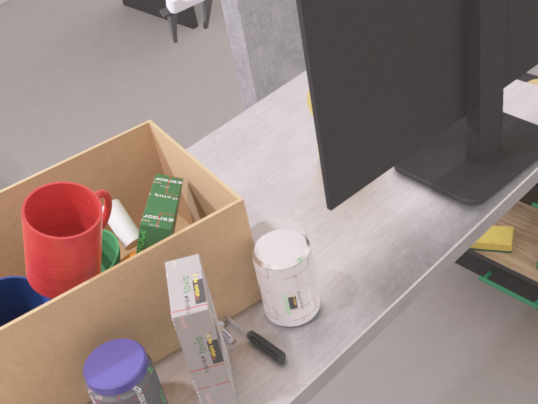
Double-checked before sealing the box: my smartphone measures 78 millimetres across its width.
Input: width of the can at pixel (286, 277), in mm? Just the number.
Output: 72
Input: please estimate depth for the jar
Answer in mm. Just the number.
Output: 873
